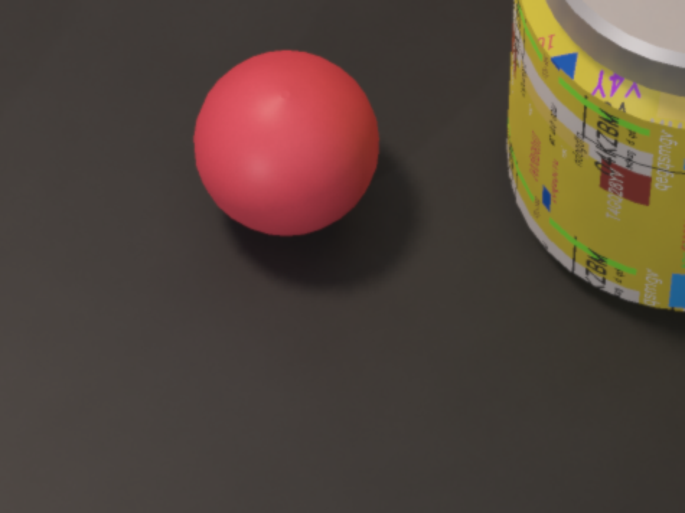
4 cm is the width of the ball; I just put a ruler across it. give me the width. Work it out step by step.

Real span = 4.0 cm (given)
Answer: 4.0 cm
